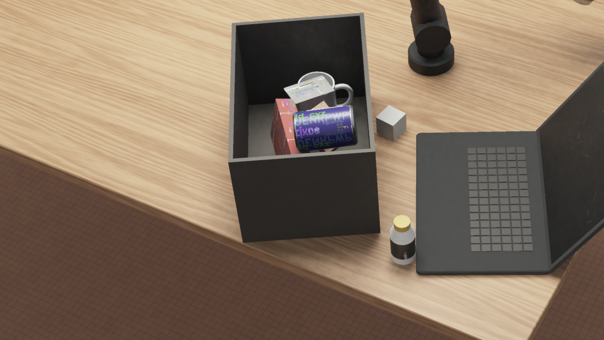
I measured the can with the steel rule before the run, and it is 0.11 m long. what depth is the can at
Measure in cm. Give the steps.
Physical span = 11.0 cm, as given
Edge pixels: (294, 132), (356, 124)
Apparent span = √((356 − 294)² + (132 − 124)²) = 63 px
Focal length ≈ 1280 px
Depth = focal length × physical span ÷ apparent span = 1280 × 11.0 ÷ 63 = 223.5 cm
